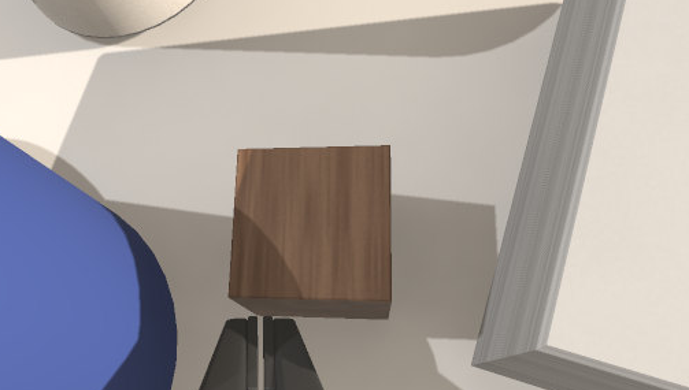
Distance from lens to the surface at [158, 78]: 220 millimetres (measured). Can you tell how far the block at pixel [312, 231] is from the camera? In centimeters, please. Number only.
15.5
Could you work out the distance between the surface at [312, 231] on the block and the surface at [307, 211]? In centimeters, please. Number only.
0.6
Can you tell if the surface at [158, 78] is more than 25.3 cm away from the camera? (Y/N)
N
